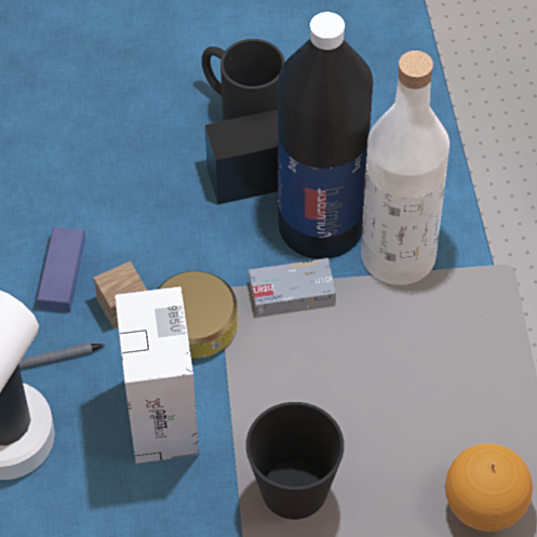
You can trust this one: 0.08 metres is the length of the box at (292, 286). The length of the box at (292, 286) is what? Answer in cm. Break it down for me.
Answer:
Actual size ~ 8.0 cm (given)
There's nothing to calculate: the length is 8.0 cm.
